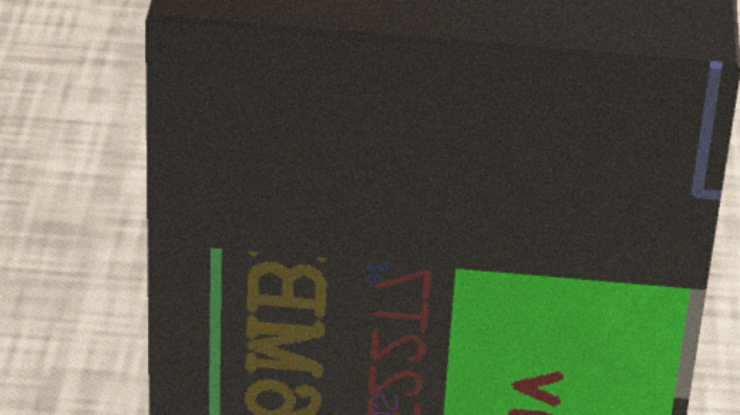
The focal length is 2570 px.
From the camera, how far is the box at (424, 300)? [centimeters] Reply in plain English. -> I'd say 42 centimetres.
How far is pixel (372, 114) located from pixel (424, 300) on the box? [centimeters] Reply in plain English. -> Around 3.7 centimetres.
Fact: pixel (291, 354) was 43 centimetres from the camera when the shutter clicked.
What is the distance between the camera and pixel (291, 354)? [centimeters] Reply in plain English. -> Depth: 43 centimetres.
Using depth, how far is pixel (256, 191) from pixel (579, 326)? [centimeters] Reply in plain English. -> 5.8 centimetres
